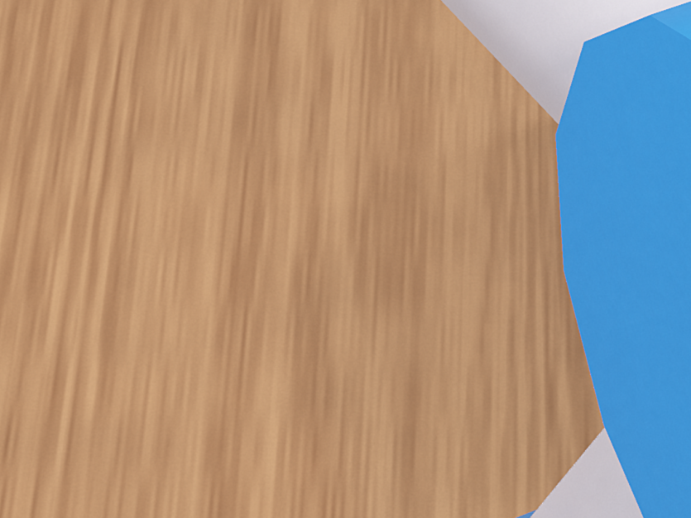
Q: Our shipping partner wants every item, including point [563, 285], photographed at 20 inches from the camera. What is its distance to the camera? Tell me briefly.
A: The distance between the lens and point [563, 285] is 27.5 inches.
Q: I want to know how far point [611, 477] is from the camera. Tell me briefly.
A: The depth of point [611, 477] is 12.5 inches.
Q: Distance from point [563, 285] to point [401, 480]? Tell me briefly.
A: Going straight from point [401, 480] to point [563, 285] covers 2.7 inches.
